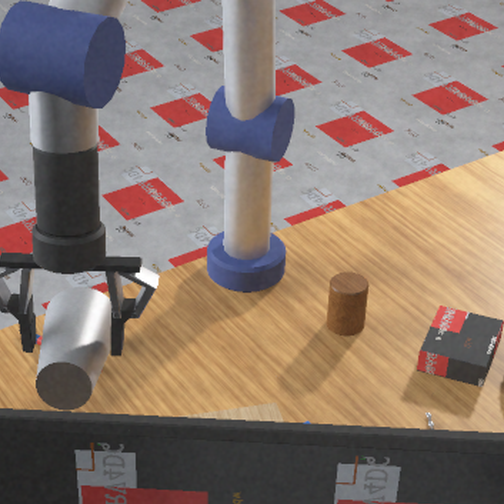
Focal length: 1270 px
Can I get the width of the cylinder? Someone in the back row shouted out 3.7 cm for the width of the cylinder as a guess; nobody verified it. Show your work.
Depth ≈ 137.8 cm
Endpoints: (329, 302), (366, 305)
Apparent size = sqrt((366 - 329)^2 + (305 - 302)^2) = 37 px
True size = depth * apparent size / focal length = 137.8 * 37 / 1270 = 4.0 cm
